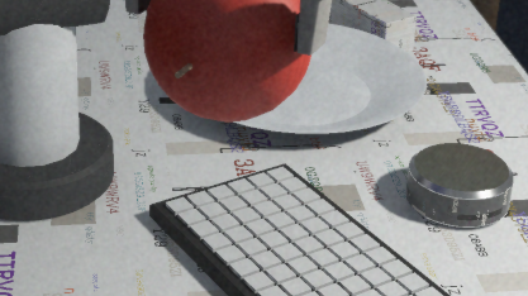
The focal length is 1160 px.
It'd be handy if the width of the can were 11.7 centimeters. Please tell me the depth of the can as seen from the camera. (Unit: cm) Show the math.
Physical size ~ 8.2 cm
Edge pixels: (408, 177), (510, 194)
Size in the image = sqrt((510 - 408)**2 + (194 - 177)**2) = 103 px
Distance = focal length * physical size / size in the image = 1160 * 8.2 / 103 = 92.3 cm
